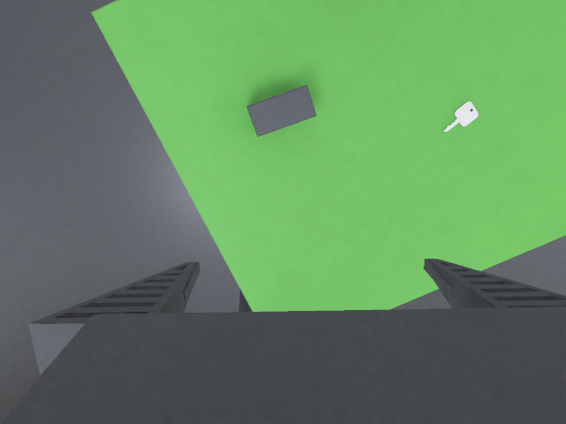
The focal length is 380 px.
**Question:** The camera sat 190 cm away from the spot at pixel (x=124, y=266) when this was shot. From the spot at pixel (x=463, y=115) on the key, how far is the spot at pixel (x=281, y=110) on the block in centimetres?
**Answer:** Straight line: 30.9 cm.

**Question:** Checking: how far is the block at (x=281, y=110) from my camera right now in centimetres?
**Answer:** The camera is 55.3 cm from the block at (x=281, y=110).

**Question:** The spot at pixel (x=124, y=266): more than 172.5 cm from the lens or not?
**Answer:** Yes.

